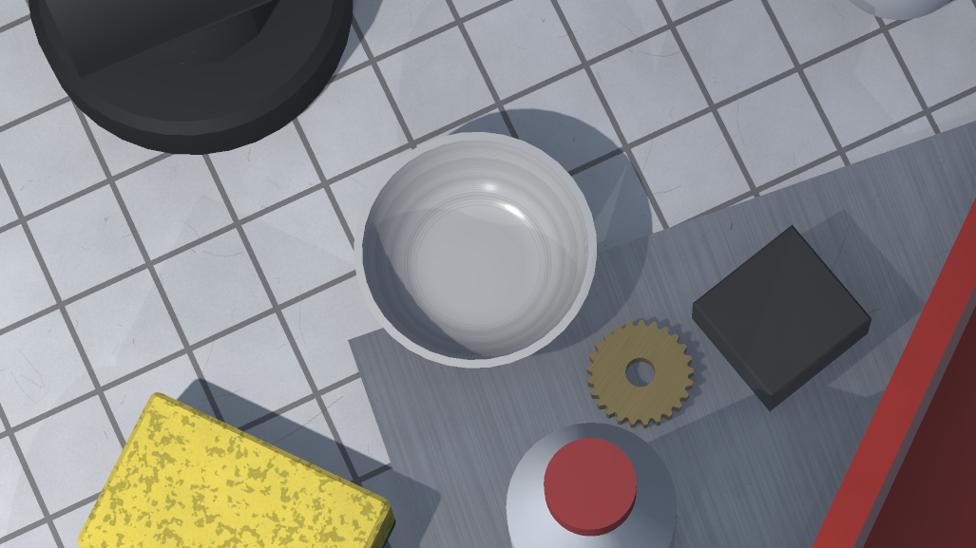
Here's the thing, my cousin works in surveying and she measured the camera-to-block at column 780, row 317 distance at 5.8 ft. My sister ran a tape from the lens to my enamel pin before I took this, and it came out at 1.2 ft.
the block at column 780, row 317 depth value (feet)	5.8
